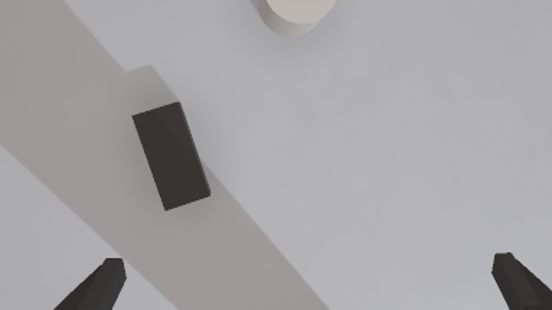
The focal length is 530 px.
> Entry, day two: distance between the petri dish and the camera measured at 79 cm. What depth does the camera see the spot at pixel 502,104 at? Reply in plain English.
It's about 47.9 cm away.
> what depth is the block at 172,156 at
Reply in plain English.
Looks like 43.1 cm.
